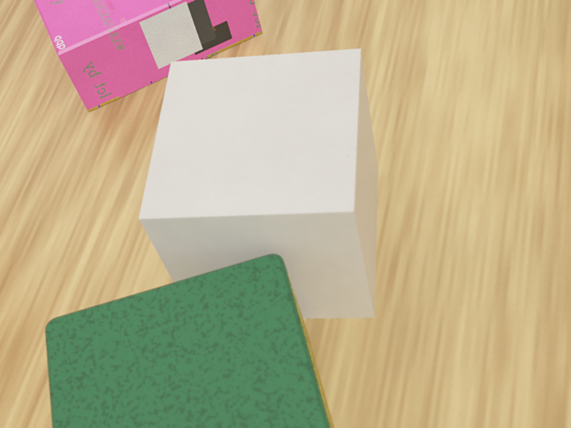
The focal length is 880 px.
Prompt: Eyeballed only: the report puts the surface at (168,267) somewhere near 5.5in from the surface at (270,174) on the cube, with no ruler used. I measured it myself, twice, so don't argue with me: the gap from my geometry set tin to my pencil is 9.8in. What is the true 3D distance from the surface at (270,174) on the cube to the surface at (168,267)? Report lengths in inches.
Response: 1.6in

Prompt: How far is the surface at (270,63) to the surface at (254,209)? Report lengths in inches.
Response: 1.9in

